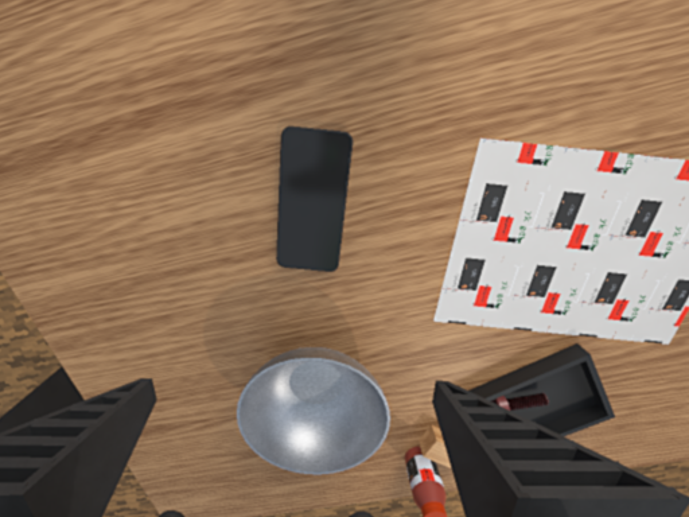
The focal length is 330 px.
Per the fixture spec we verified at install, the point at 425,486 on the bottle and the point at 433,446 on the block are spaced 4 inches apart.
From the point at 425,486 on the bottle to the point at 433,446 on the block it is 4 inches.
